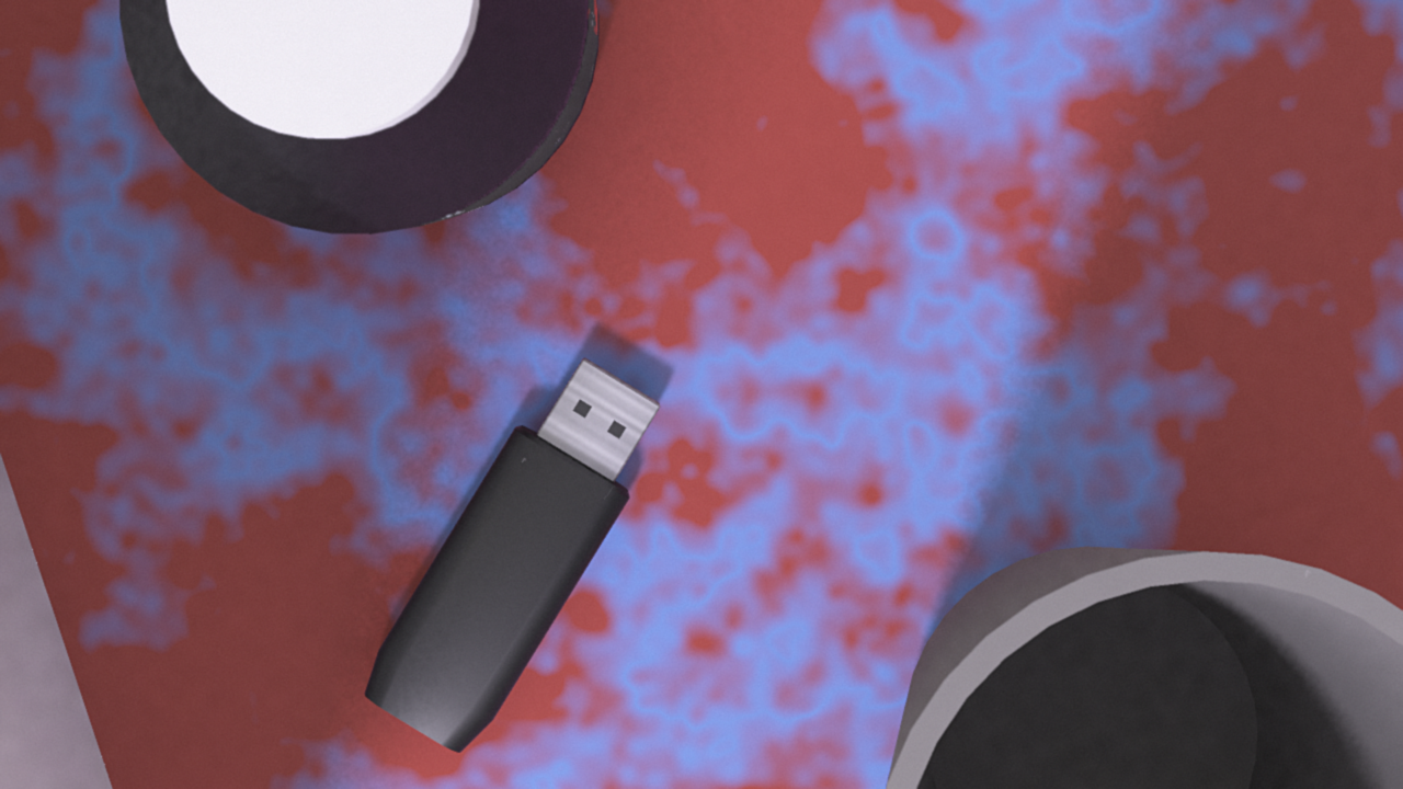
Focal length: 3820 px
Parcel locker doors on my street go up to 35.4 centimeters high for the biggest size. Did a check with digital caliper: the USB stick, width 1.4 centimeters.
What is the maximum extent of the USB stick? 4.3 centimeters end to end.
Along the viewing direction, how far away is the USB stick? That's 39.9 centimeters.
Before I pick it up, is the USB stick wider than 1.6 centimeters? No.
